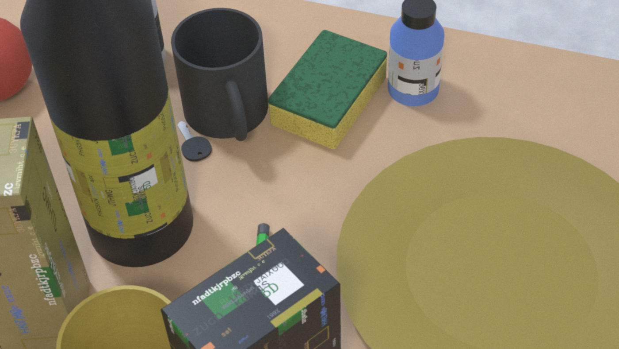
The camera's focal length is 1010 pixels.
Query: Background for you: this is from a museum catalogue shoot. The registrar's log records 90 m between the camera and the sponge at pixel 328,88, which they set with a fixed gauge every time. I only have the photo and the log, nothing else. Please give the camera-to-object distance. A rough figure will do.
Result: 90 m can't be right. It looks like about 90cm.
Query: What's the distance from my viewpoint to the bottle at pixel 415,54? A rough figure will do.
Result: 88cm
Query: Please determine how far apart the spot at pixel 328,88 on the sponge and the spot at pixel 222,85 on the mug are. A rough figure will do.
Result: 10cm
